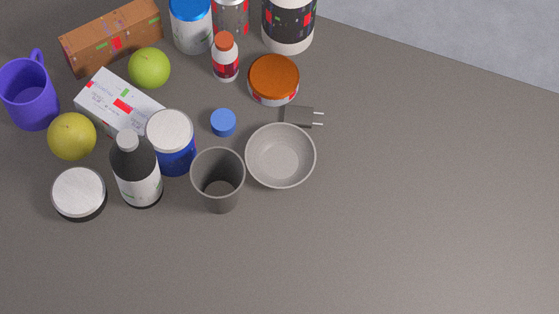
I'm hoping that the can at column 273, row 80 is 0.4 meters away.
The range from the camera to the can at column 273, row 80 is 1.64 meters.
